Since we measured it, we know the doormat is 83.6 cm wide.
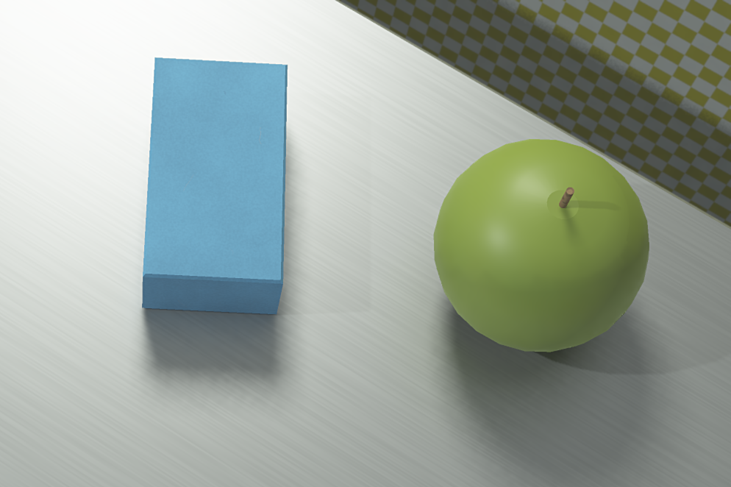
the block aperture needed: 4.5 cm.
